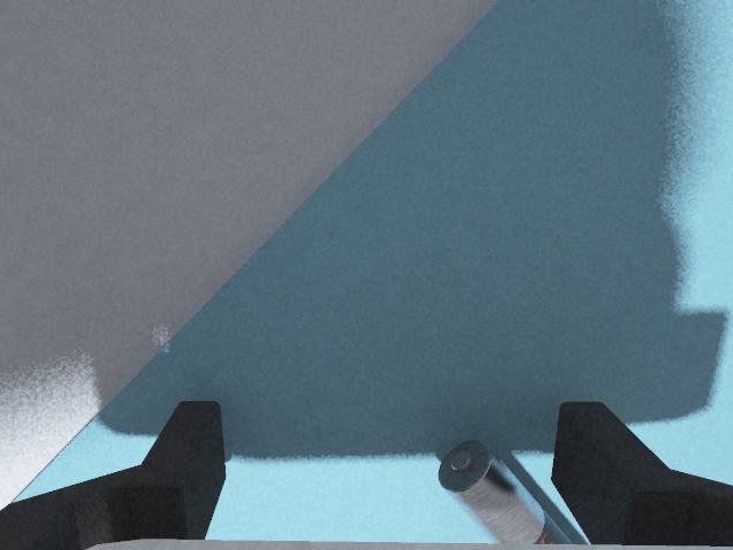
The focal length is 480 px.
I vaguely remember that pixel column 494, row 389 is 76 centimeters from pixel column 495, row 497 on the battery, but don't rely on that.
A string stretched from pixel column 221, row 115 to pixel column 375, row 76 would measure 3 centimeters.
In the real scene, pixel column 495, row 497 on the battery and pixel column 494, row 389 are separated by 2 centimeters, point to point.
